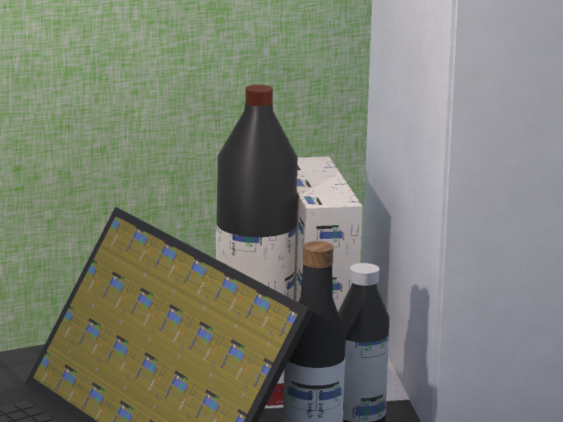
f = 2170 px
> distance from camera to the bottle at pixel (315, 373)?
about 2.1 m
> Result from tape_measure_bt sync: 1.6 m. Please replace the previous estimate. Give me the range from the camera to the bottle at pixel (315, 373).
1.6 m
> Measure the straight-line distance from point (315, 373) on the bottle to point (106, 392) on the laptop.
about 0.2 m
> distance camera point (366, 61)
about 2.2 m
